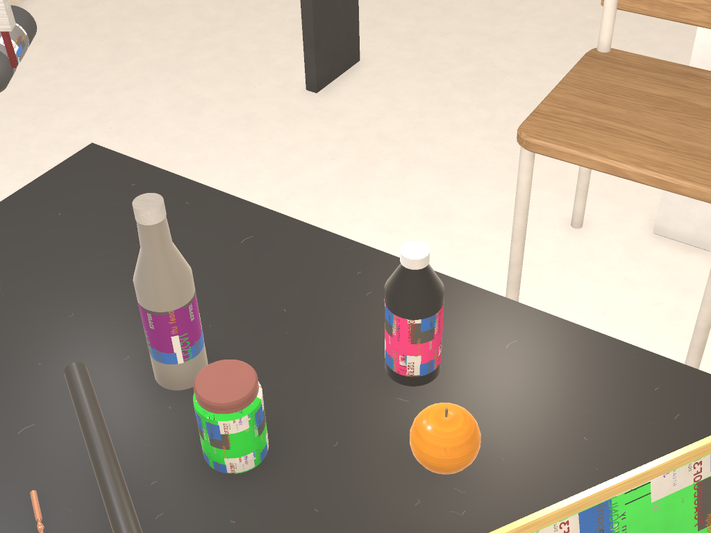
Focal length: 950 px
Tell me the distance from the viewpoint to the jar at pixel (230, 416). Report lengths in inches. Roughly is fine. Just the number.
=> 35
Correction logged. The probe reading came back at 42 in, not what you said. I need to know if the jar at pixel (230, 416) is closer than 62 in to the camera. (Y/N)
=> Y.
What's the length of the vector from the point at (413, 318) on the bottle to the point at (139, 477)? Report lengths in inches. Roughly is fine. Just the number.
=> 15
